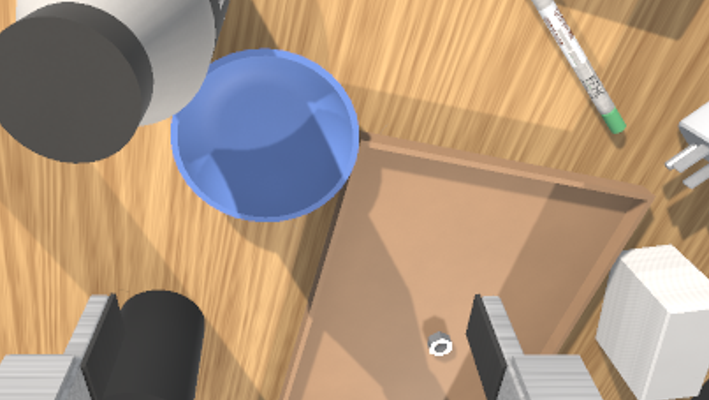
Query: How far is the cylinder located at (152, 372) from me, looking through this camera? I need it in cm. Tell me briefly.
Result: That's 25.4 cm.
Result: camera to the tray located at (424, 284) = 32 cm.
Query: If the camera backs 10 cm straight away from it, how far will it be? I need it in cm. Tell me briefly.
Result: Going by the figure you gave, it's 42 cm.
